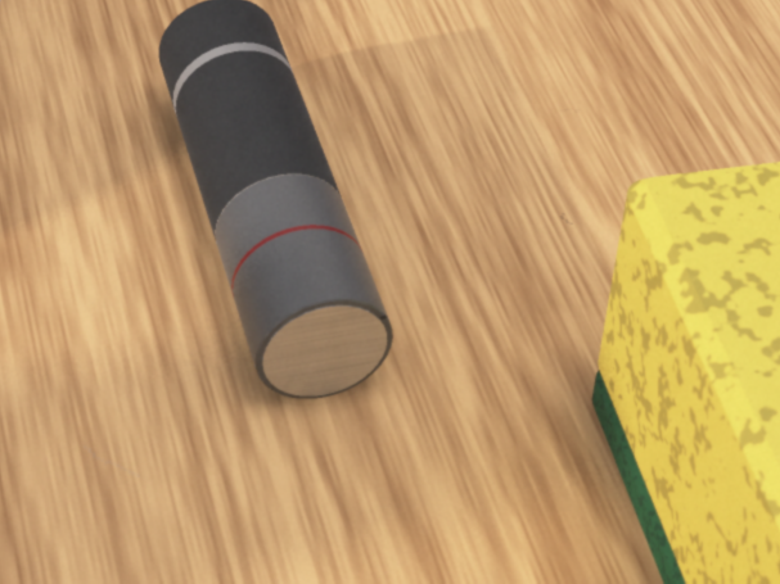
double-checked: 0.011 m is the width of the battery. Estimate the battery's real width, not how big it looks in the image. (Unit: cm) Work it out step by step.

Physical span ~ 1.1 cm (from the question)
There's nothing to calculate: the width is 1.1 cm.
